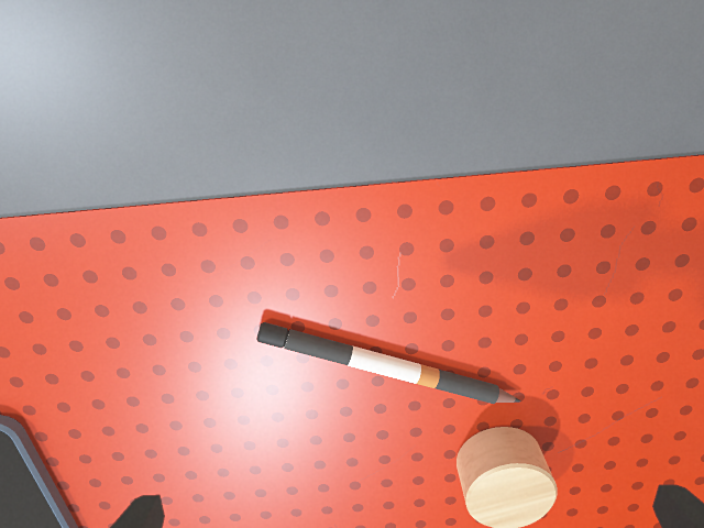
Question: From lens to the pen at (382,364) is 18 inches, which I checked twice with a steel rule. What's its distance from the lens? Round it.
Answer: The stated value is 18 inches.

